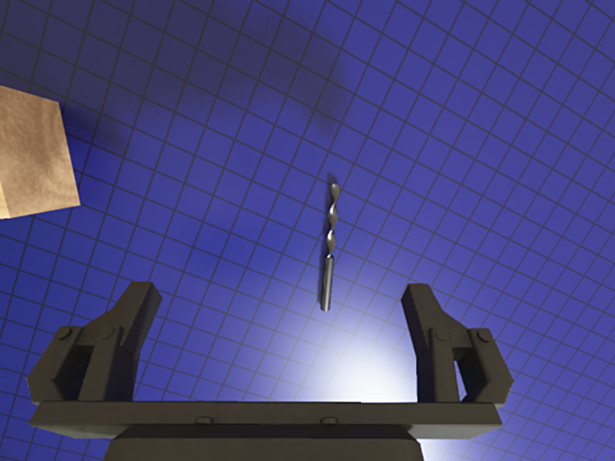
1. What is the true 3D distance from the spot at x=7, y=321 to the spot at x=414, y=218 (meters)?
0.258 metres.
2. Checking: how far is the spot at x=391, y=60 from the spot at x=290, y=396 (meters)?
0.227 metres.
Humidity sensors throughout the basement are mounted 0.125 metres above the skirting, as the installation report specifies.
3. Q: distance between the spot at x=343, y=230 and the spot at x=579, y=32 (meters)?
0.179 metres.
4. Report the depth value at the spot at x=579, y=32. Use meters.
0.161 metres.
